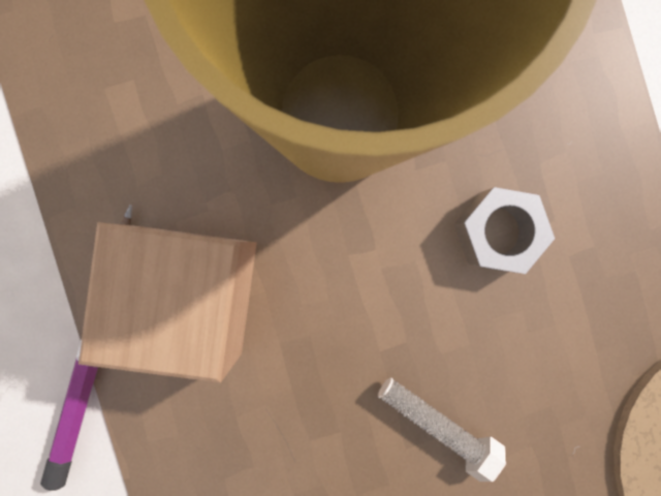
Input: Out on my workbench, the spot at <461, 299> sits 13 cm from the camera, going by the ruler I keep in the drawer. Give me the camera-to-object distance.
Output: 13 cm
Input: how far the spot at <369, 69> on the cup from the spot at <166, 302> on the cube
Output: approximately 7.5 cm
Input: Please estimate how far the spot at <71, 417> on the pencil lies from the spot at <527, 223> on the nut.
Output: approximately 12.1 cm
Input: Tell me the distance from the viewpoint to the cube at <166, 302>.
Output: approximately 10 cm
